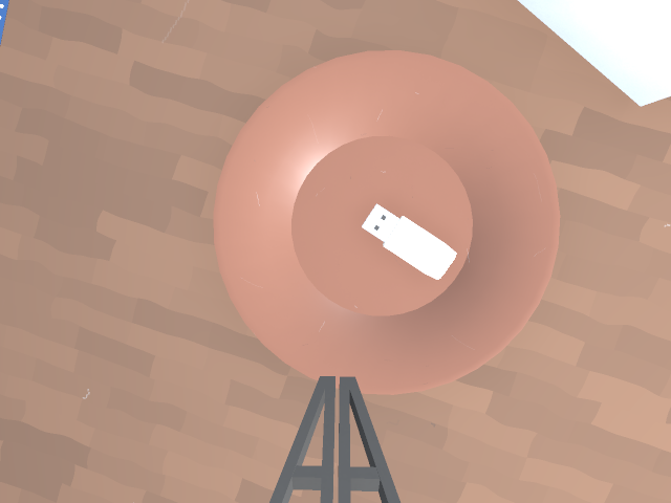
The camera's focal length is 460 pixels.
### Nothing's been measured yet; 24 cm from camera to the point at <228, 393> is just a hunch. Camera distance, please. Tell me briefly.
It's about 22 cm away.

